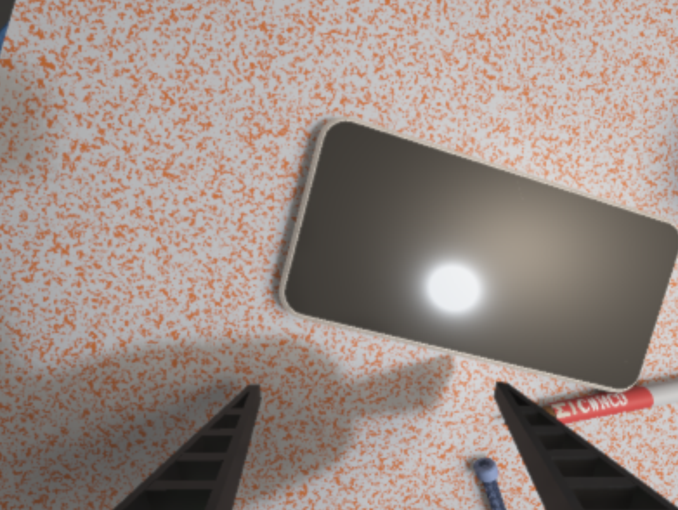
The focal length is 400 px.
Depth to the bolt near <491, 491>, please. about 16.1 cm
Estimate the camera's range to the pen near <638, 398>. about 16.4 cm
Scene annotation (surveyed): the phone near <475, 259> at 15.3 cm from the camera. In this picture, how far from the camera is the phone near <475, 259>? 15.3 cm
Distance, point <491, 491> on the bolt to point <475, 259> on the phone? about 9.8 cm
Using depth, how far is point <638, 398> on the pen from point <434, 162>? about 13.3 cm
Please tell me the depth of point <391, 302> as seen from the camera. about 15 cm
